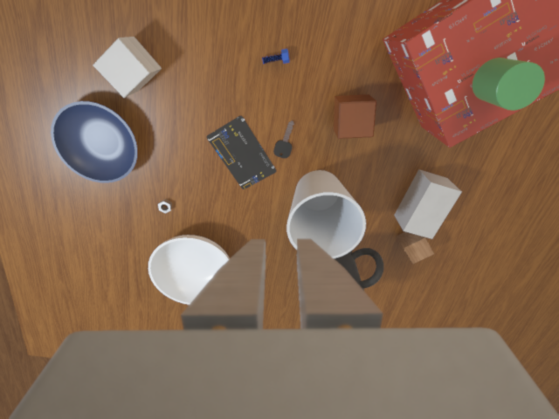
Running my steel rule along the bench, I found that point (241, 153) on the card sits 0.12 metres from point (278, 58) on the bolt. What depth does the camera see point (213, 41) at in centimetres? Approx. 36.8 centimeters.
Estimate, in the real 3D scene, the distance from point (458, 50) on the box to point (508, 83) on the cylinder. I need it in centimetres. Approx. 5.3 centimeters.
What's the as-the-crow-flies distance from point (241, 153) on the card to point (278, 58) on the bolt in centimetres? 12 centimeters.
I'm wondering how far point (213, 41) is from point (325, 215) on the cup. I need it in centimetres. Approx. 24.6 centimeters.
